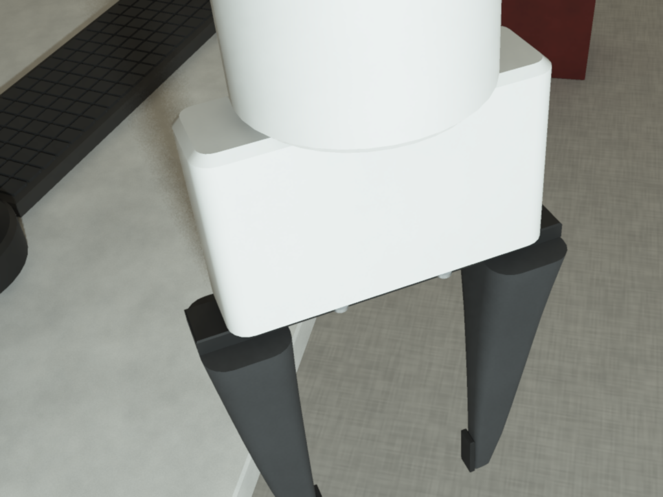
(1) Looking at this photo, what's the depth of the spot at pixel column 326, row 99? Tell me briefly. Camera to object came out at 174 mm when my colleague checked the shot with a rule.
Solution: The z-distance from the camera to the spot at pixel column 326, row 99 is 174 mm.
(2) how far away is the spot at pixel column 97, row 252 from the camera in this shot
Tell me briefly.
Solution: The spot at pixel column 97, row 252 is at a depth of 601 mm.
